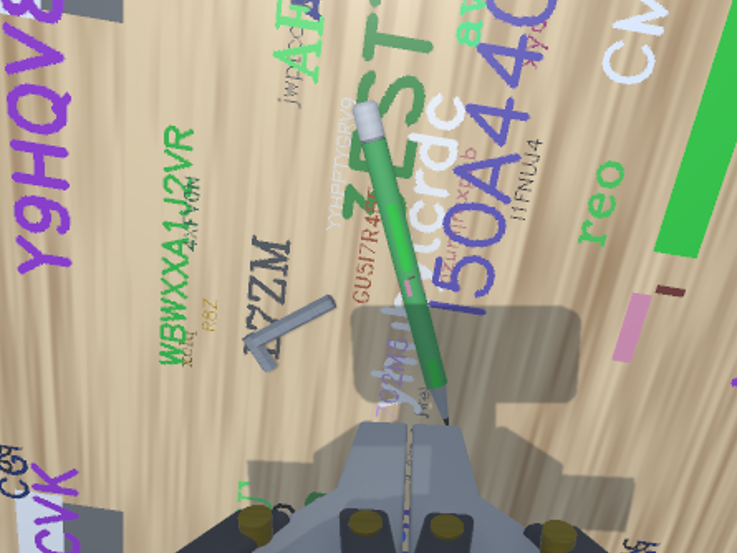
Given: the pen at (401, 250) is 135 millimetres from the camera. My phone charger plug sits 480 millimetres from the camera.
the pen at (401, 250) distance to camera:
135 millimetres
